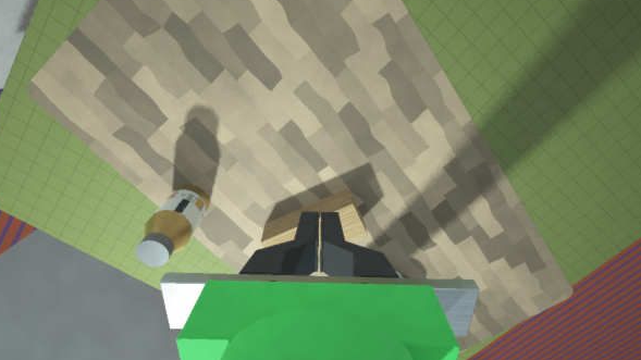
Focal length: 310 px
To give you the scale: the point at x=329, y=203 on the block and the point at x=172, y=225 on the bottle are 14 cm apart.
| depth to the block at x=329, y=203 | 30.4 cm. |
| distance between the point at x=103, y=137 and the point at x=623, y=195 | 52.4 cm. |
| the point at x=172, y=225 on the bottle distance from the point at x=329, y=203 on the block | 14 cm. |
